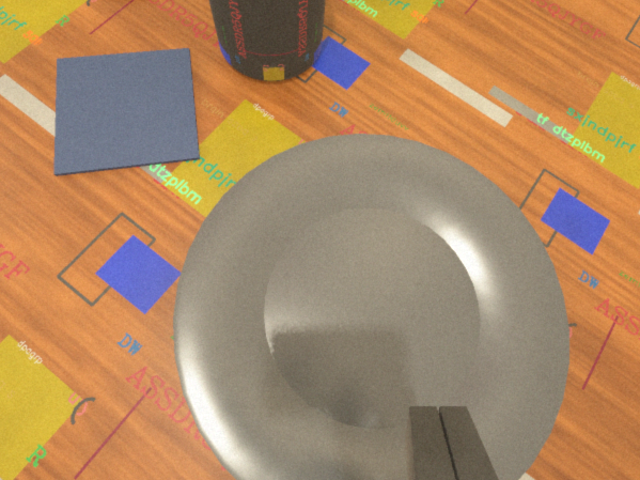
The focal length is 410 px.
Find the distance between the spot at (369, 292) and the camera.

24.3 centimetres

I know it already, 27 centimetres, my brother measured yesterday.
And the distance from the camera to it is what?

27 centimetres

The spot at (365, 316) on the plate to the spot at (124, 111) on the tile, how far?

22.8 centimetres

